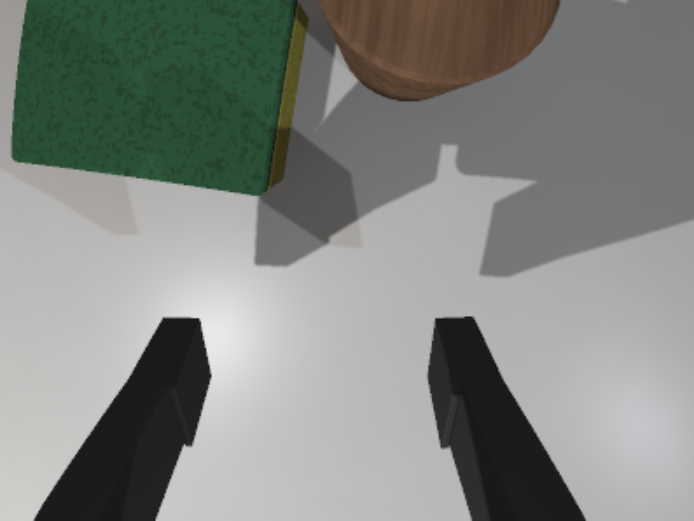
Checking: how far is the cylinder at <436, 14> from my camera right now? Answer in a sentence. In camera coordinates, the cylinder at <436, 14> has a depth of 3.3 inches.
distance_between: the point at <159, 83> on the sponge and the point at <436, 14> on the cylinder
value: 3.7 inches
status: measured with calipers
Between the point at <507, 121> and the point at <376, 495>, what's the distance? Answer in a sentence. The point at <507, 121> and the point at <376, 495> are 6.9 inches apart.
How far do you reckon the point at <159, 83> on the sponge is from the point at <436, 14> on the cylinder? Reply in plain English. Straight-line distance, the point at <159, 83> on the sponge to the point at <436, 14> on the cylinder: 3.7 inches.
